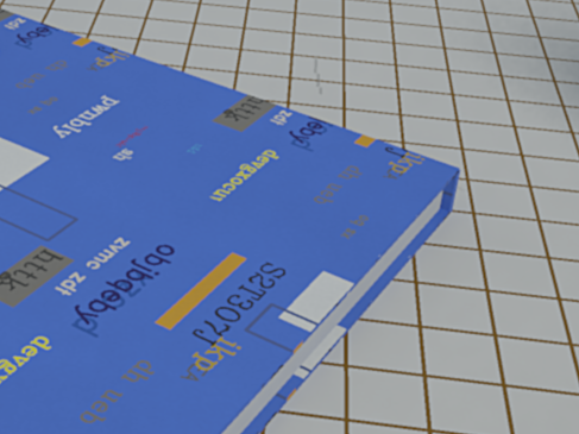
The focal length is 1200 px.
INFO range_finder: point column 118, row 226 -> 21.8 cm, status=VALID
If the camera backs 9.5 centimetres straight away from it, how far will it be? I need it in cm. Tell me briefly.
That comes to 31.3 centimetres.
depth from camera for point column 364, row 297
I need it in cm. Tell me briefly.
Point column 364, row 297 has a depth from the camera of 22.5 centimetres.
